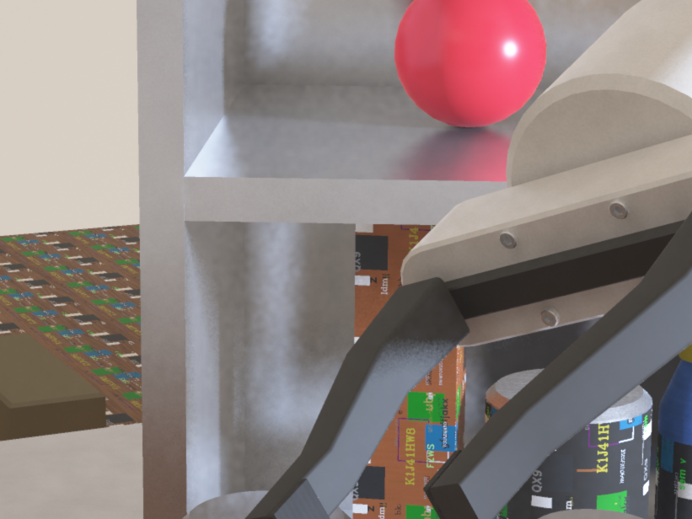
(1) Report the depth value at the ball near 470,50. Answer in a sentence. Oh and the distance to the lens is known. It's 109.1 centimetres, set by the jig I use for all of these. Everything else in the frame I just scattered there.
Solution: It's 109.1 centimetres away.
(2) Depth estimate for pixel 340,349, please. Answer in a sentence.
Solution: That's 133.8 centimetres.
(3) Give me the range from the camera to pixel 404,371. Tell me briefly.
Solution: 63.6 centimetres from the camera.
